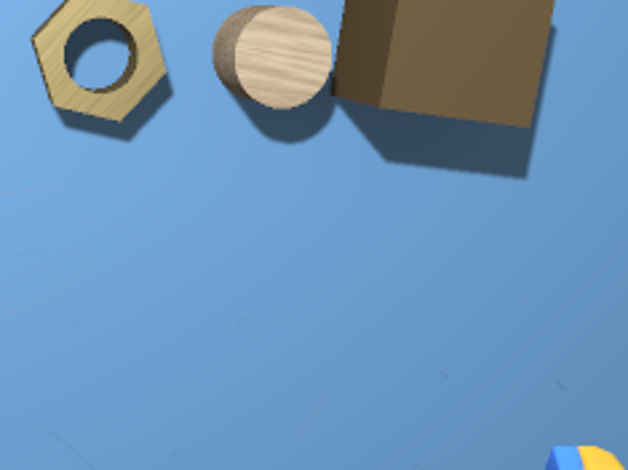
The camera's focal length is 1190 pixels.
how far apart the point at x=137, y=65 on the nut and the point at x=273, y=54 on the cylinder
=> around 4 cm
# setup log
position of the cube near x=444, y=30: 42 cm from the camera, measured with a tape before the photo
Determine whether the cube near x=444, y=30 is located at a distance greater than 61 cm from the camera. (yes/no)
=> no
